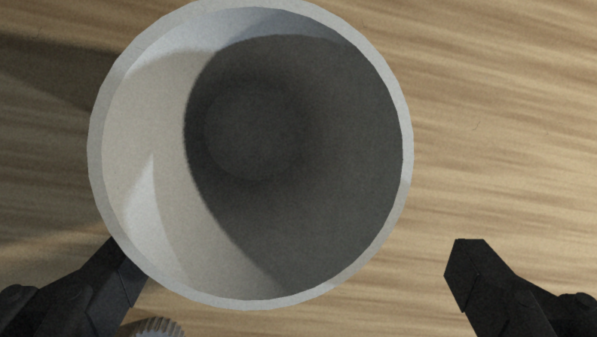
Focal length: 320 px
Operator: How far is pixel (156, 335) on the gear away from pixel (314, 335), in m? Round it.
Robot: 0.09 meters
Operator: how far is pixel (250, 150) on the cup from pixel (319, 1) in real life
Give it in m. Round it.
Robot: 0.08 meters
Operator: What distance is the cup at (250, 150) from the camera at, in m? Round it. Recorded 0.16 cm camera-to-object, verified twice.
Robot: 0.16 cm can't be right. It looks like about 0.16 meters.
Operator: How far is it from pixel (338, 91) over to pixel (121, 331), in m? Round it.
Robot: 0.17 meters
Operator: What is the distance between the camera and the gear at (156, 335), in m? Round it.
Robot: 0.17 meters
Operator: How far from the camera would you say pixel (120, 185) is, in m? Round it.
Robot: 0.08 meters
